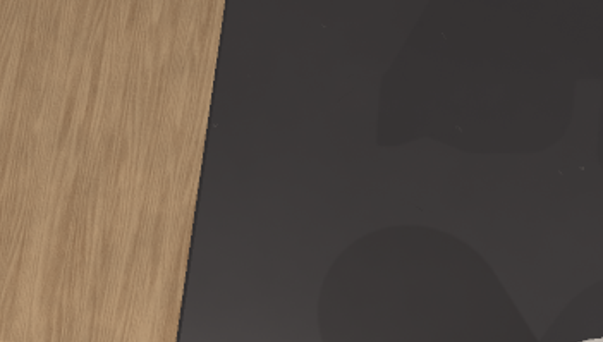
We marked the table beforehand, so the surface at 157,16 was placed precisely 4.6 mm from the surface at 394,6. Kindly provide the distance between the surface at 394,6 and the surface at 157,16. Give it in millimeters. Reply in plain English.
I think there's been a mix-up: it looks like 882 mm, not 4.6 mm.
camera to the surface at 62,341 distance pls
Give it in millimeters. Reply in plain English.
Roughly 1185 mm from the viewpoint.
